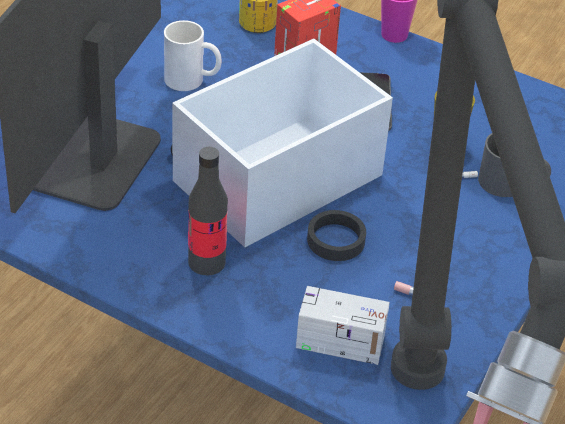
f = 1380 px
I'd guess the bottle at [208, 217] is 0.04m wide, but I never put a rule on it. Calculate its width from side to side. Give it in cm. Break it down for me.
Distance from the camera ≈ 210.8 cm
Opposite edges: (188, 210), (226, 211)
Size in pixels = √((226 − 188)² + (211 − 210)²) = 38 px
Physical size = distance from the camera × size in pixels / focal length = 210.8 × 38 / 1380 = 5.8 cm
